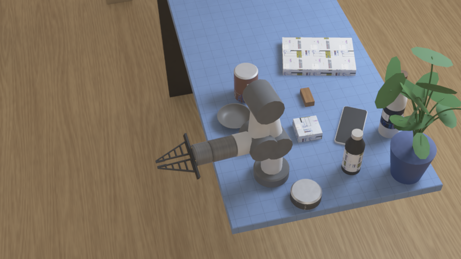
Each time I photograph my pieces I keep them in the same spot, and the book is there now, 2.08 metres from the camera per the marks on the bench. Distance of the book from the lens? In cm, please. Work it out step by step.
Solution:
Depth = 208.0 cm (given)
So the depth is 208.0 cm.
